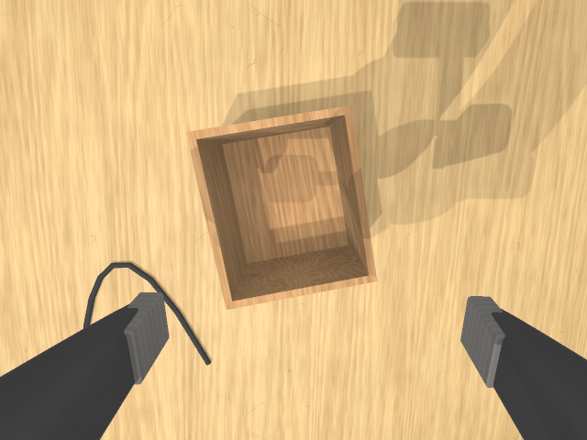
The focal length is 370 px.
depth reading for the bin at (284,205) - 271 mm
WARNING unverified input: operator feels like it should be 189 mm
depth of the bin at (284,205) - 271 mm
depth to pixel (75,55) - 257 mm
